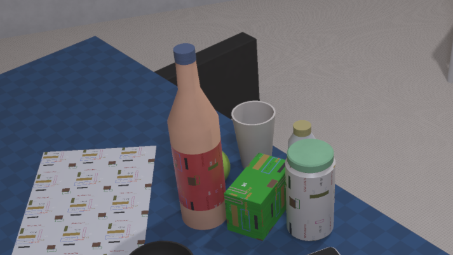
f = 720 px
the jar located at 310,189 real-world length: 15.9 cm.
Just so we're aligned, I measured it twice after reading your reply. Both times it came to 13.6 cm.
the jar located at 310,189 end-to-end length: 13.6 cm.
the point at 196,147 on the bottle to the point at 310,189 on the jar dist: 15.3 cm.
